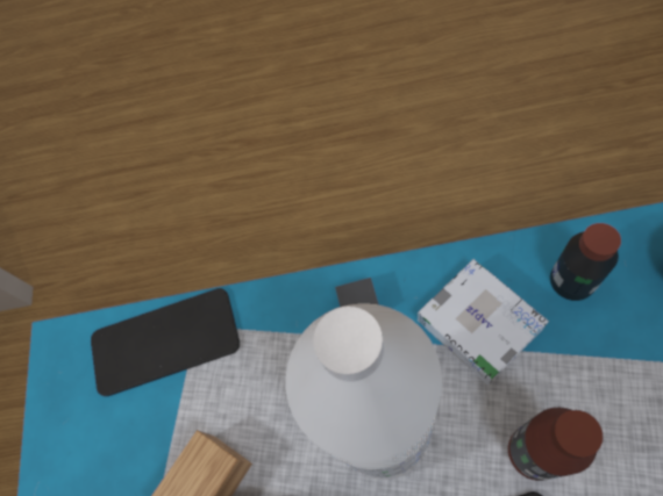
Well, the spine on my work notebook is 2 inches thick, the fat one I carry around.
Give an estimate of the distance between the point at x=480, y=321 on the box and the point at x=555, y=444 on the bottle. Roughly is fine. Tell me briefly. Looks like 6 inches.
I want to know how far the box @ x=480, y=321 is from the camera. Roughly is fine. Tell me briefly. 21 inches, roughly.
